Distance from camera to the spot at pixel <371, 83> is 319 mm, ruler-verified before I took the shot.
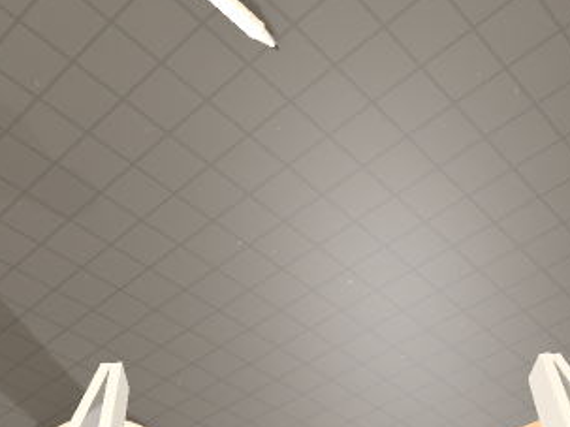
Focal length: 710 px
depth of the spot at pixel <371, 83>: 319 mm
